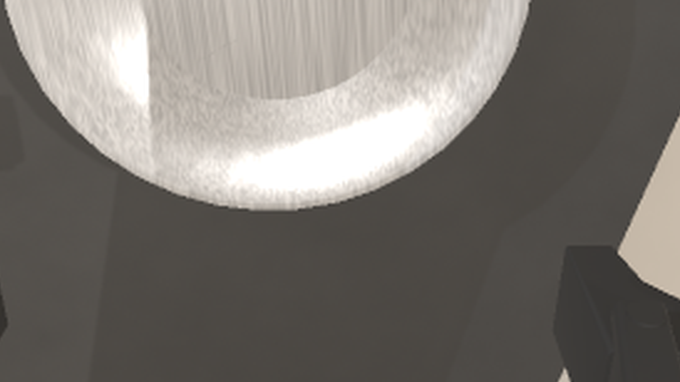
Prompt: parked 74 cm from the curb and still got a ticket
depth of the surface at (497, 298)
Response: 35.7 cm.

